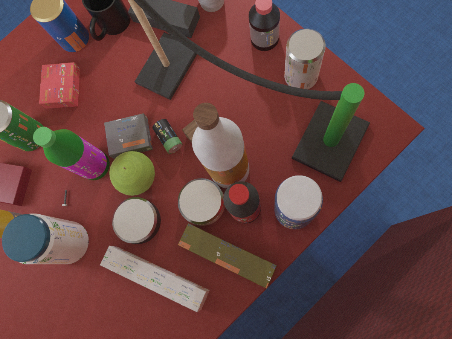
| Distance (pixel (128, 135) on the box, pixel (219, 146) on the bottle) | 296 mm |
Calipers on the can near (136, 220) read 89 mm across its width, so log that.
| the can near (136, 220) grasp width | 89 mm |
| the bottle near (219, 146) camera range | 575 mm |
